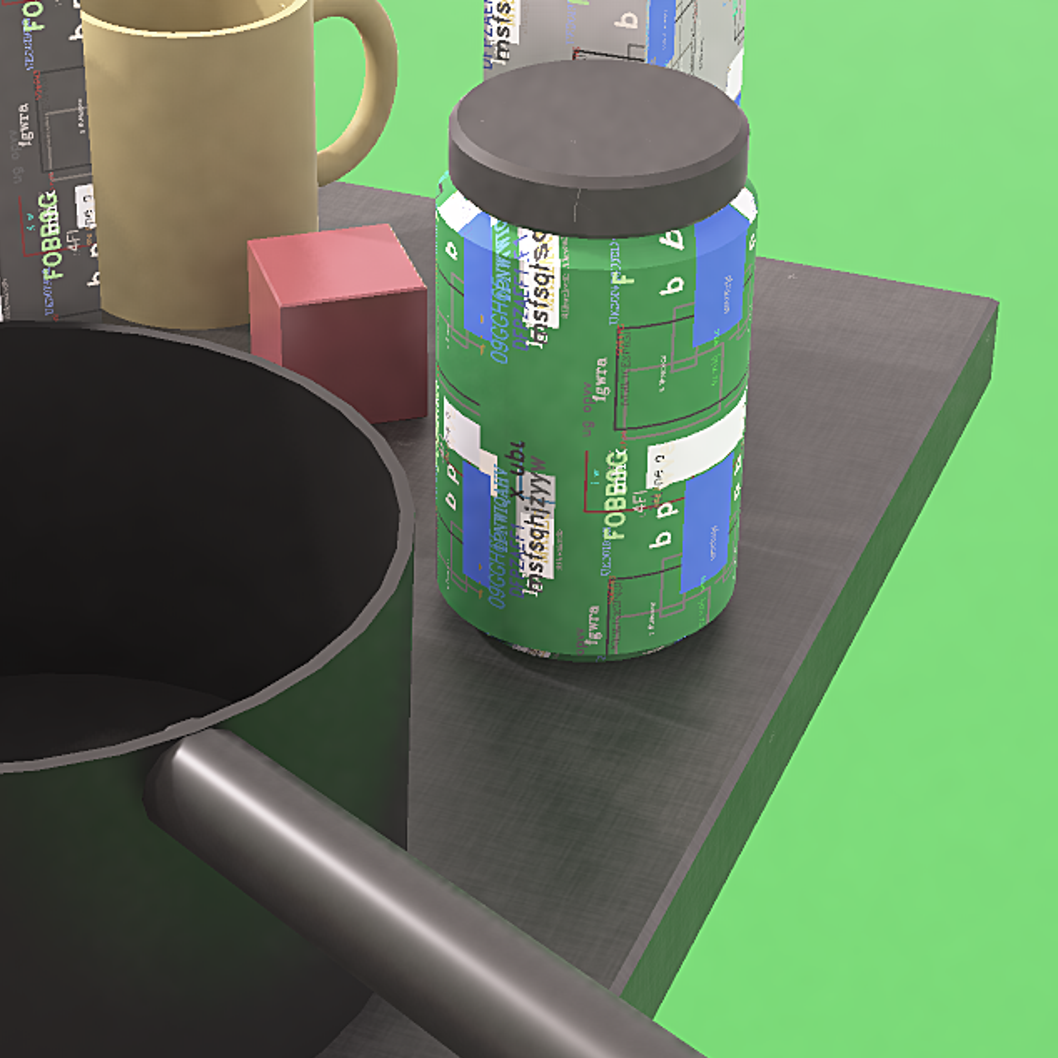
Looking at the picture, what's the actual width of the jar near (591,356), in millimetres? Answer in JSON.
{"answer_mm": 72}
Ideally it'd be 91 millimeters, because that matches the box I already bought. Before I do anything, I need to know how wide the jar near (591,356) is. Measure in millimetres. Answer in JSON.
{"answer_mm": 72}
